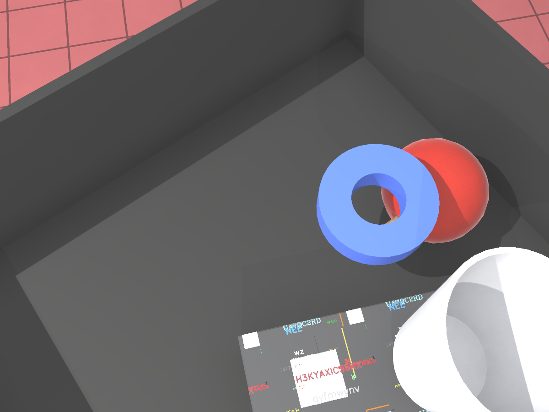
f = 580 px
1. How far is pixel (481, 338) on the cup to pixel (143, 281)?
22.3 centimeters
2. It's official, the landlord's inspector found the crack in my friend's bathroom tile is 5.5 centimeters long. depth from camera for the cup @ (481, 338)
34.1 centimeters
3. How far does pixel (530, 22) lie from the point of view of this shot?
49.5 centimeters
